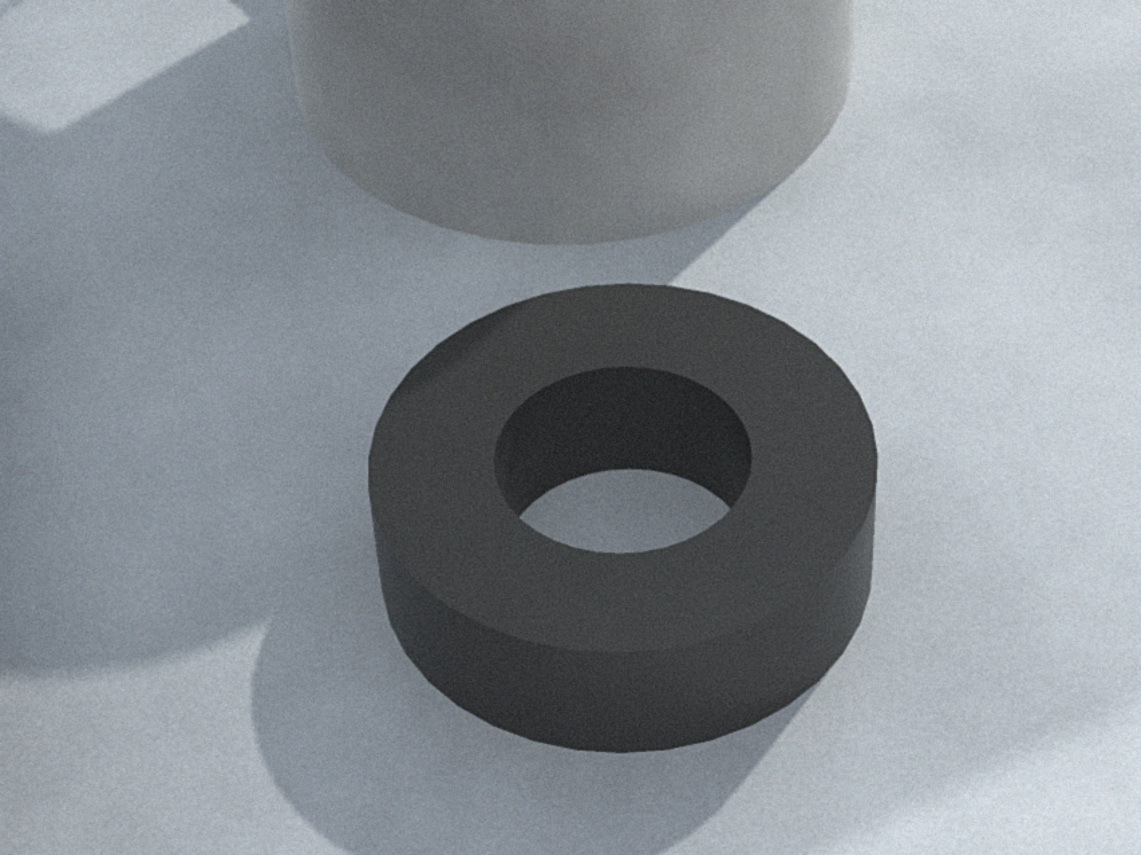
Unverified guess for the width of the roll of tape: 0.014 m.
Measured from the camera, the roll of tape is 0.351 m away.
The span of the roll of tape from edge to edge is 0.061 m.
